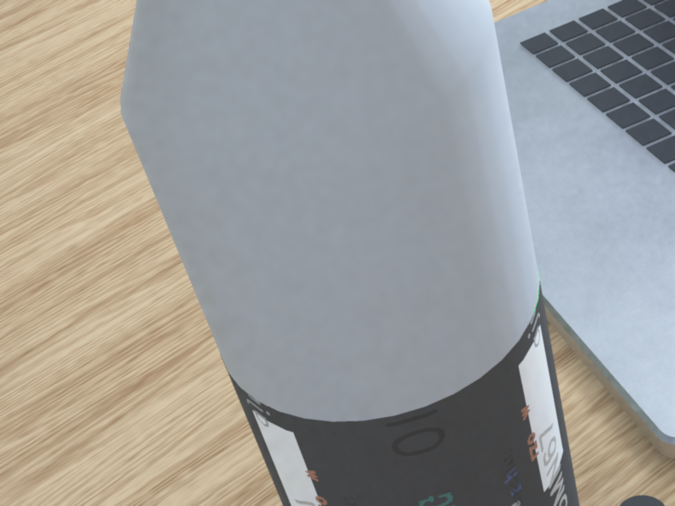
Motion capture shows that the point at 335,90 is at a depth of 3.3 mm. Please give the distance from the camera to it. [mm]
Roughly 239 mm. The 3.3 mm figure must have the wrong number or unit.
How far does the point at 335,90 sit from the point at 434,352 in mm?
About 72 mm.
